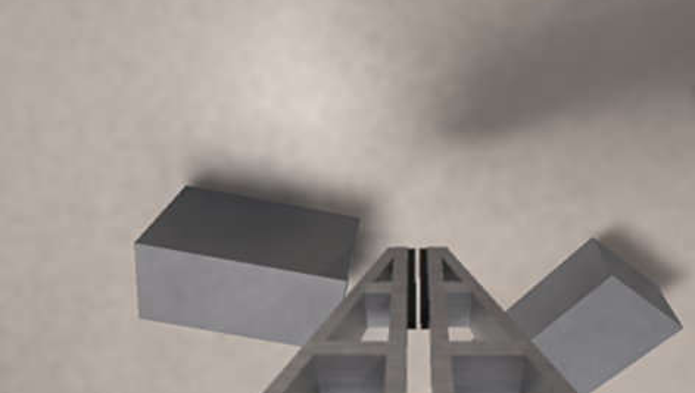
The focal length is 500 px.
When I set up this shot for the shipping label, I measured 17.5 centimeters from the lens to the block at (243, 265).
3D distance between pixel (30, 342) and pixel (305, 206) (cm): 16.7
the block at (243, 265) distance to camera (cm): 17.5
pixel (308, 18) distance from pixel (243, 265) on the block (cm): 8.7
